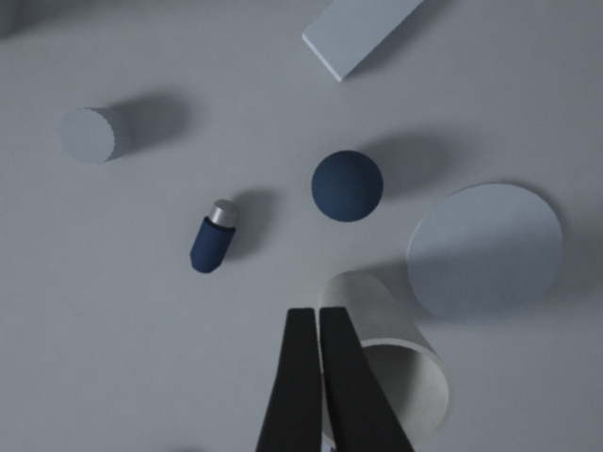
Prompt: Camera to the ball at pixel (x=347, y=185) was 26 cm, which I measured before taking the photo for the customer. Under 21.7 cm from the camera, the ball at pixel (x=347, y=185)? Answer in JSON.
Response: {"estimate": false}

